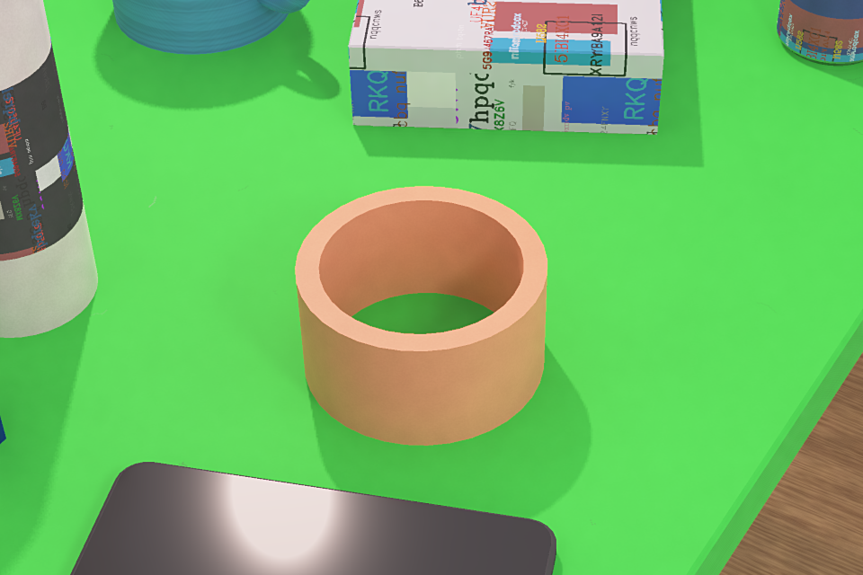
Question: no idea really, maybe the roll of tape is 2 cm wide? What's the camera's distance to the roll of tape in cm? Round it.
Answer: approx. 60 cm

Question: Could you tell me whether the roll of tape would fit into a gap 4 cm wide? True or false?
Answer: false

